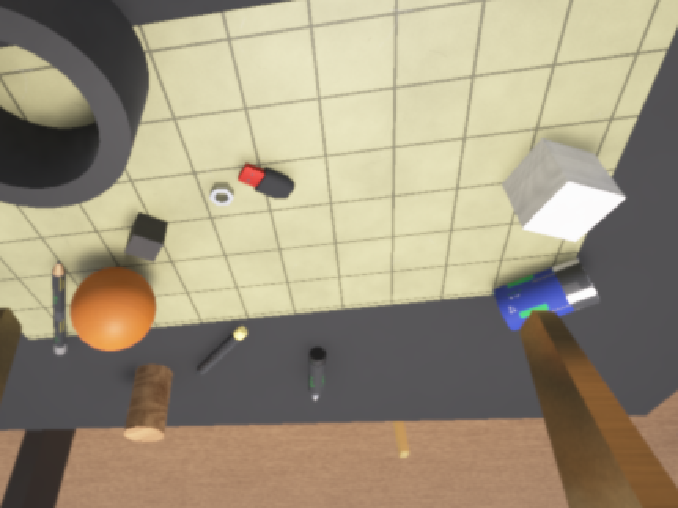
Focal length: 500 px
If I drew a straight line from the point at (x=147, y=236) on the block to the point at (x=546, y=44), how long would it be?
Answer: 24cm
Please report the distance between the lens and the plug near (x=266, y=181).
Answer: 28.1cm
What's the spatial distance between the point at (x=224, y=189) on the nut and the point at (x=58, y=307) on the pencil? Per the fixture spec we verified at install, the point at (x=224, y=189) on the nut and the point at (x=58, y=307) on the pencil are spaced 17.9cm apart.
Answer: 17.9cm
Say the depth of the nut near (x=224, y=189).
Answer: 28.6cm
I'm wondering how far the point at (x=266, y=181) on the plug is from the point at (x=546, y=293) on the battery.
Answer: 21.5cm
